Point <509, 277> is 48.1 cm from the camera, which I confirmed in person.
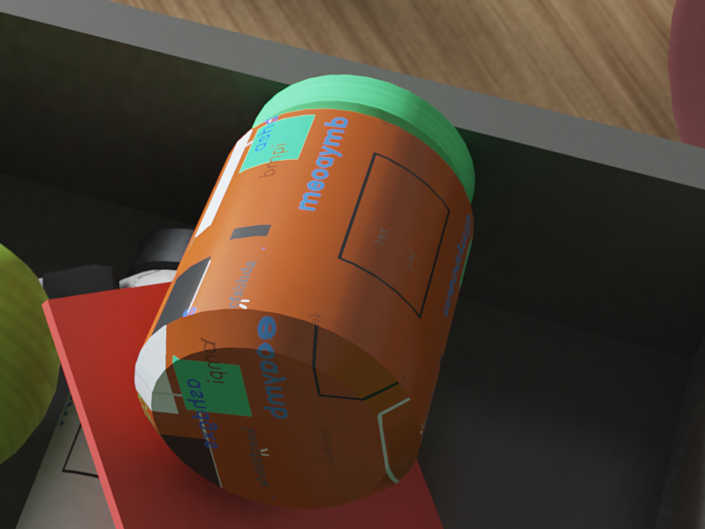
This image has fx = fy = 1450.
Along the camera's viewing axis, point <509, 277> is 48.1 cm out.
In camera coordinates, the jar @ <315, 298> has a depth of 32.7 cm.
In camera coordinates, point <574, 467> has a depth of 48.3 cm.
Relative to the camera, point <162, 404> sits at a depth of 34.6 cm.
